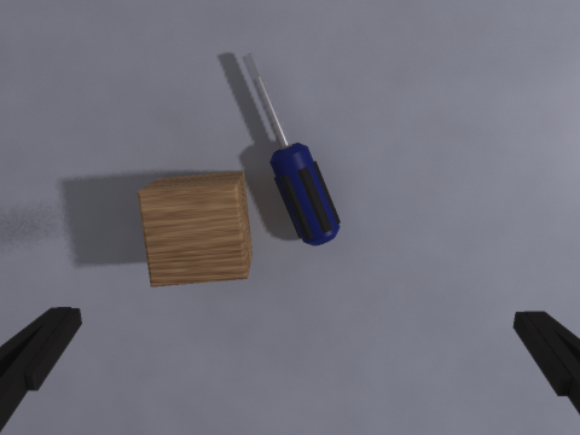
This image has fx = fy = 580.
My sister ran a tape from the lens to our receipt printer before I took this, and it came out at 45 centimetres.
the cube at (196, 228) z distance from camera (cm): 22.4
